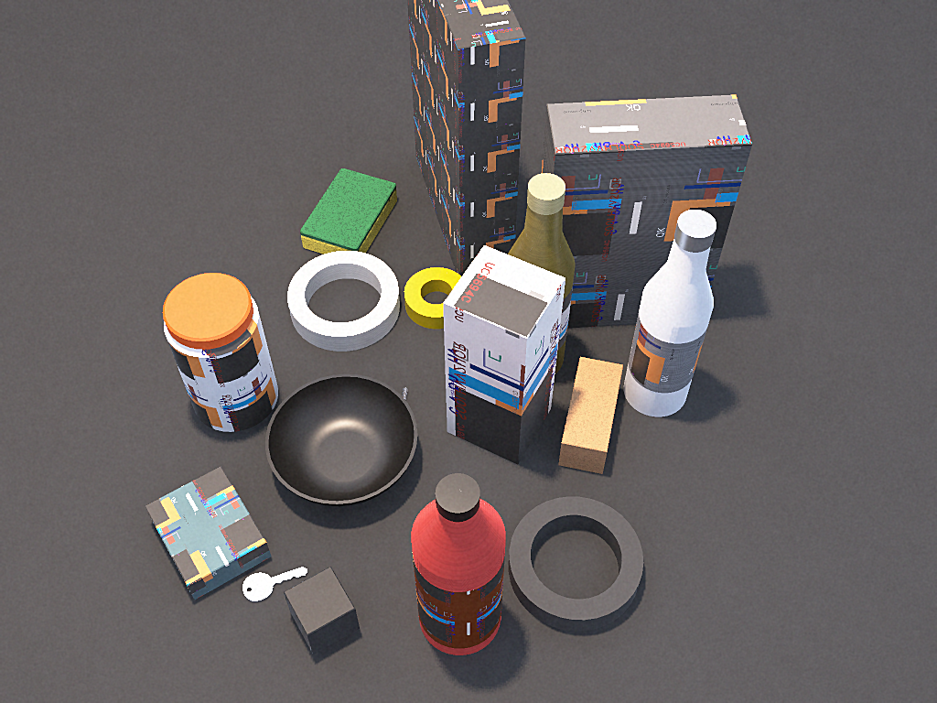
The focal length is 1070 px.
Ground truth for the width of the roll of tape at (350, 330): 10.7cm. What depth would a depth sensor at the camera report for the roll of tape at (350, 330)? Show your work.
Real size = 10.7 cm (given)
Endpoints: (289, 308), (398, 293)
Size in the image = sqrt((398 - 289)^2 + (308 - 293)^2) = 110 px
Depth = focal length * real size / size in the image = 1070 * 10.7 / 110 = 104.1 cm
